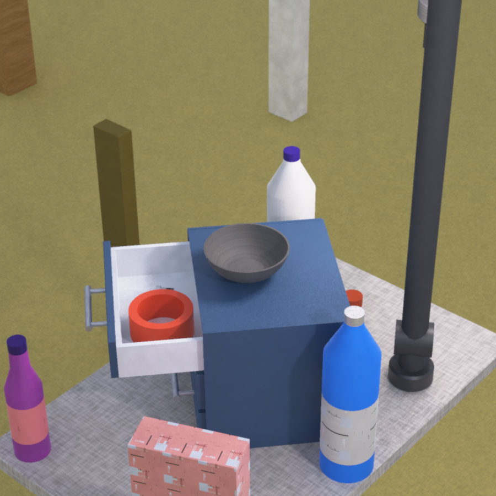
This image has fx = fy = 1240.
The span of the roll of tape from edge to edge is 0.1 m.
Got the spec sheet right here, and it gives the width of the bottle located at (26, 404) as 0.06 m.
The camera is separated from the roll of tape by 2.08 m.
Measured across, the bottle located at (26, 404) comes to 0.06 m.
